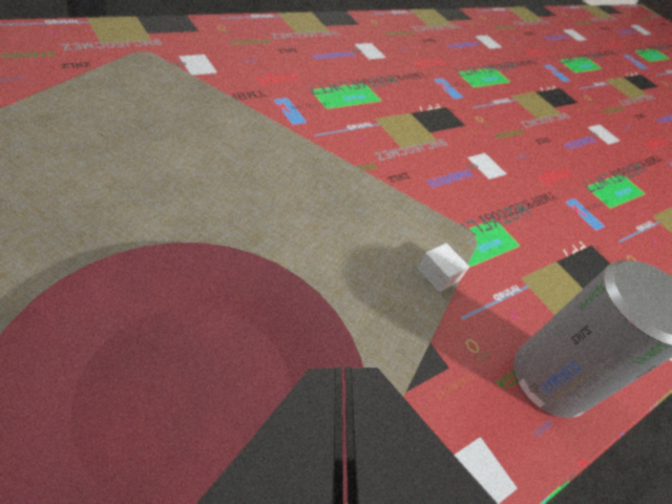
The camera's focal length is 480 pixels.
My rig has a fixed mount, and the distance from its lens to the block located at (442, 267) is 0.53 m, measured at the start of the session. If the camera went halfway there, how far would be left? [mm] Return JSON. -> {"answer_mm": 265}
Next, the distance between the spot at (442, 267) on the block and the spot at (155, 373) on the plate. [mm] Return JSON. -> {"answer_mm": 309}
